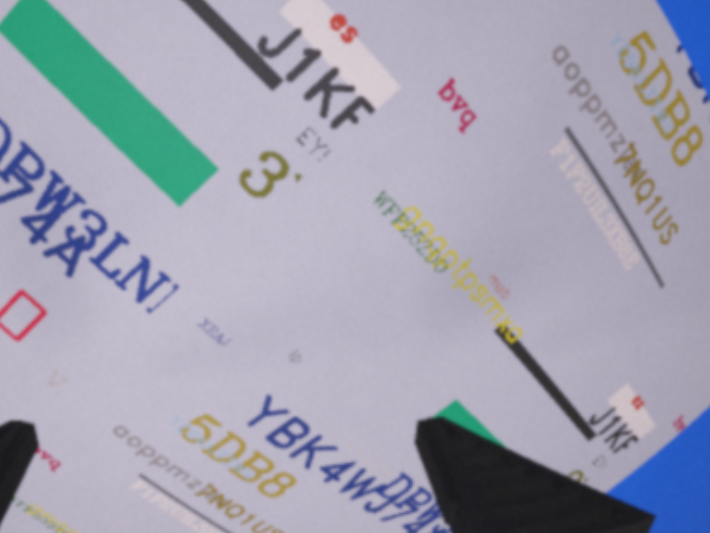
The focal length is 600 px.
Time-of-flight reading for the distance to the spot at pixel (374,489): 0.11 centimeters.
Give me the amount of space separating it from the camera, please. That 0.11 centimeters doesn't fit this picture. I'd estimate 15 centimeters.
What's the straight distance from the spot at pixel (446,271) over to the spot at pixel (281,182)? 4 centimeters
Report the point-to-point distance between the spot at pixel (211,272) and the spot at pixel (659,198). 10 centimeters
